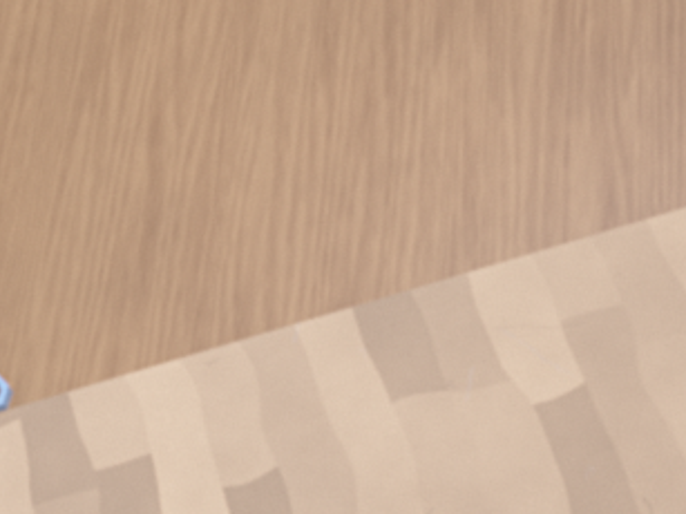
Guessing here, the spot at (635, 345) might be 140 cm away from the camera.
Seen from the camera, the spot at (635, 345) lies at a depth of 43.8 cm.
